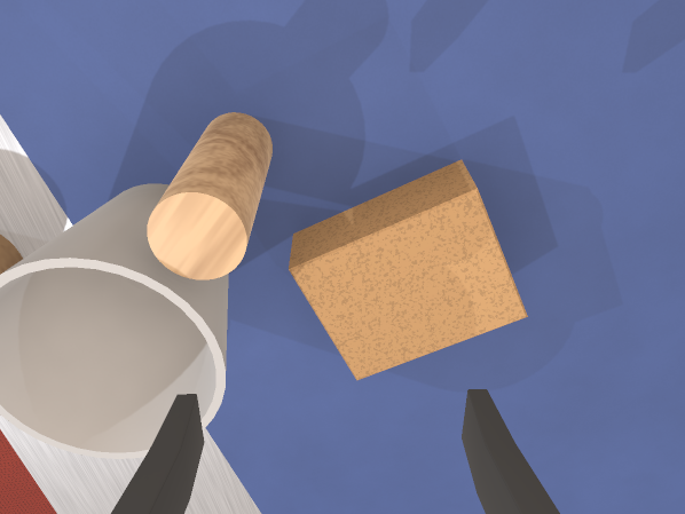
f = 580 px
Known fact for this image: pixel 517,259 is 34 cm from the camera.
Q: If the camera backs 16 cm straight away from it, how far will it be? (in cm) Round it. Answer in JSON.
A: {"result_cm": 50}
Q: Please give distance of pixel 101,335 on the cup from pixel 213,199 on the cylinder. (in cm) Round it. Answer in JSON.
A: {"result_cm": 14}
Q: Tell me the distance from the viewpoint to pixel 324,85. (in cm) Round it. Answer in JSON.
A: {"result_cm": 29}
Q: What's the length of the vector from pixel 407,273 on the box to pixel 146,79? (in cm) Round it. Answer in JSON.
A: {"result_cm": 16}
